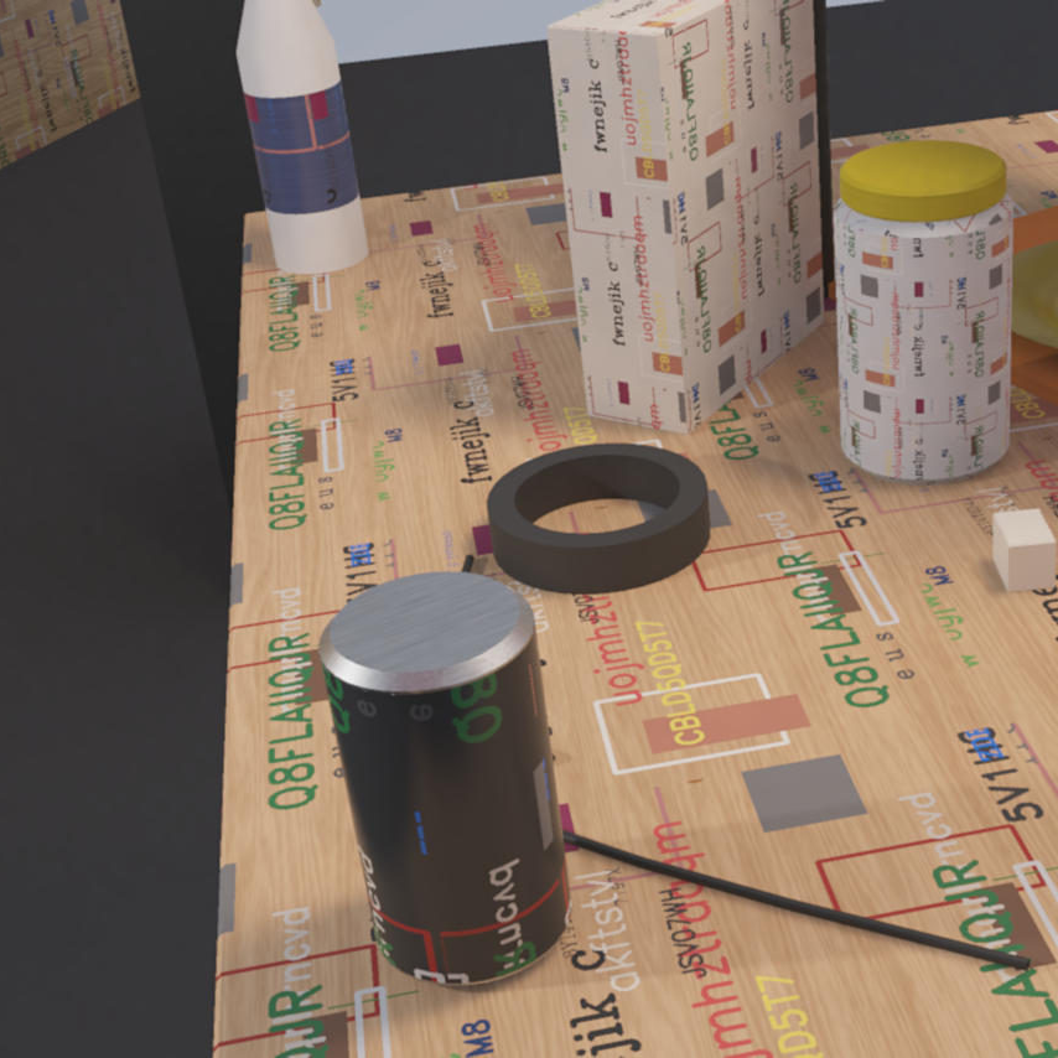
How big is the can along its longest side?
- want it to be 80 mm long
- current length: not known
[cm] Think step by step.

Distance ~ 58.4 cm
Opposite edges: (415, 575), (495, 980)
Span in the image = sqrt((495 - 415)**2 + (980 - 575)**2) = 413 px
Focal length ~ 1830 px
Real span = distance * span in the image / focal length = 58.4 * 413 / 1830 = 13.2 cm
